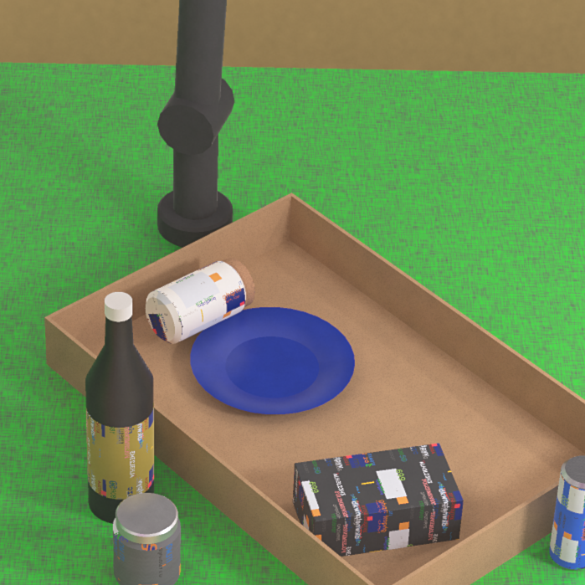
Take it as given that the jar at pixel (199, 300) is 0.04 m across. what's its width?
0.04 m
